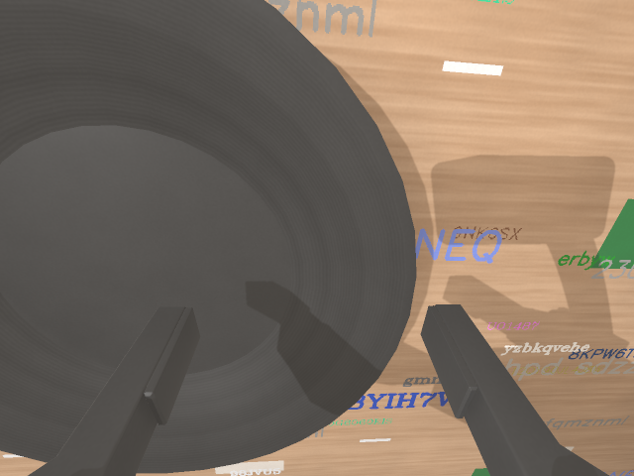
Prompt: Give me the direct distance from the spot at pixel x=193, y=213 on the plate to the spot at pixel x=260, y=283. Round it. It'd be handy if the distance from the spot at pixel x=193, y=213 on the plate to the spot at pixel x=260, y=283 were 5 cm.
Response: 4 cm

